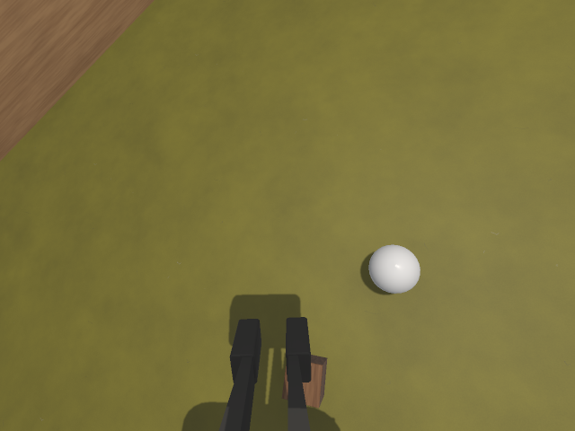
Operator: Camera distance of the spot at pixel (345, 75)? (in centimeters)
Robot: 31.7 centimeters
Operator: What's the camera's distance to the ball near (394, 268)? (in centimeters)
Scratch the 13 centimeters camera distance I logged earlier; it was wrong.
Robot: 20.3 centimeters
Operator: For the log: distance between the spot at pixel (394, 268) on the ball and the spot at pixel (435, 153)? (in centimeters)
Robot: 13.3 centimeters
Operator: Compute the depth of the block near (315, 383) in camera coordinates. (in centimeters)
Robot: 20.3 centimeters
